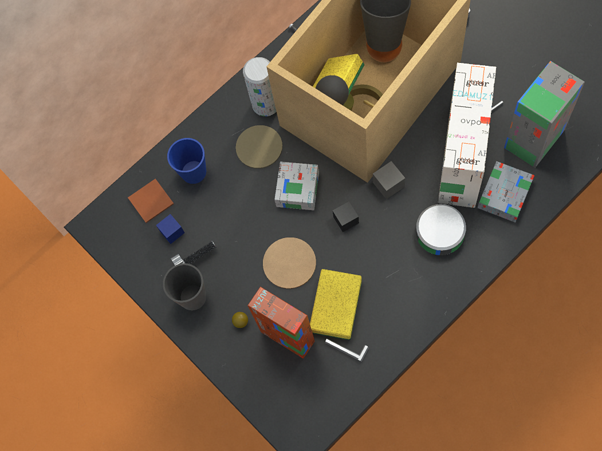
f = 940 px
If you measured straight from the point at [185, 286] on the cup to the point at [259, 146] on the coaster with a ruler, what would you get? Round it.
1 ft

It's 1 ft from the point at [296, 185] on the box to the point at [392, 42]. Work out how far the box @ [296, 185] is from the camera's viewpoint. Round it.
5 ft

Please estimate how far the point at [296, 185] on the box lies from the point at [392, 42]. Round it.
1 ft

